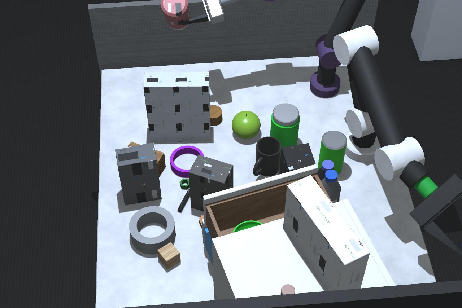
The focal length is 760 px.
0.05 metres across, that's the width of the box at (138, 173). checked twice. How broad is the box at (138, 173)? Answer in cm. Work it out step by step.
Real size = 5.0 cm (as stated)
Answer: 5.0 cm
